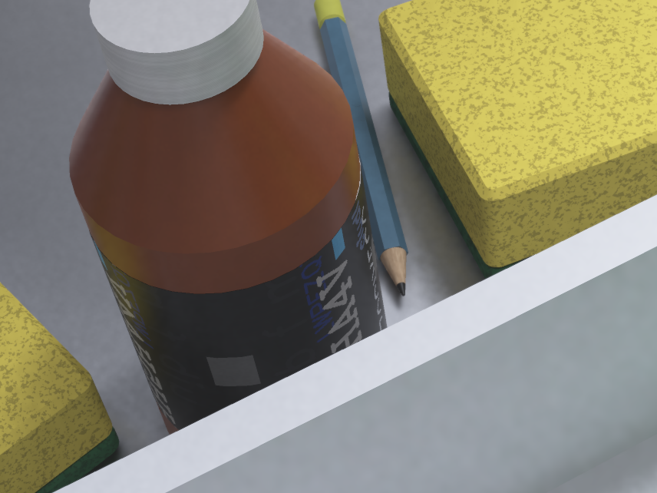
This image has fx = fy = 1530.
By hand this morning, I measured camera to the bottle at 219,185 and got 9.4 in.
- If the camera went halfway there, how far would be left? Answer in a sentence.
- That would be 4.7 in.
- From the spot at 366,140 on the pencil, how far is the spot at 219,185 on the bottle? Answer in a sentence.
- I get 4.4 in.
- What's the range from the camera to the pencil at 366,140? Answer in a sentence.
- The camera is 13.6 in from the pencil at 366,140.
